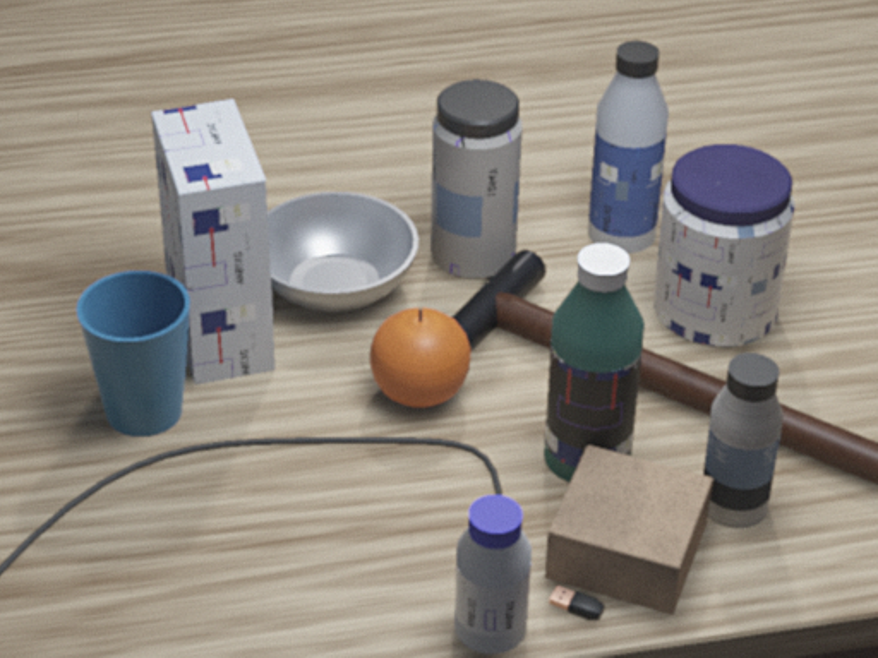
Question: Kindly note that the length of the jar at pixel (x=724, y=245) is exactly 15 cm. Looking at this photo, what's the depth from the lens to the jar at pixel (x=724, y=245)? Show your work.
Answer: Actual size = 15.0 cm (your figure)
Opposite edges: (708, 344), (737, 144)
Size in pixels = sqrt((737 - 708)^2 + (344 - 144)^2) = 202 px
Focal length: about 1910 px
Distance = focal length * actual size / size in pixels = 1910 * 15.0 / 202 = 141.8 cm
